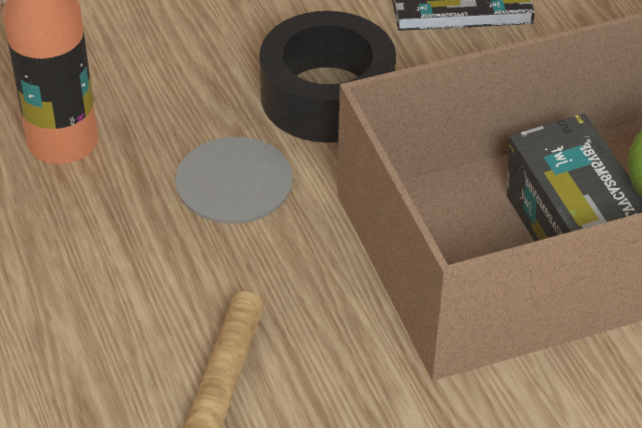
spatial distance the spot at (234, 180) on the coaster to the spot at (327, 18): 17.6 cm.
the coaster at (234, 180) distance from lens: 122.3 cm.
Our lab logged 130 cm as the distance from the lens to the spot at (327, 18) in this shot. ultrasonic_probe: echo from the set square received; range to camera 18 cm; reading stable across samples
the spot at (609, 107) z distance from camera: 125.6 cm.
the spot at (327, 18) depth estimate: 130 cm.
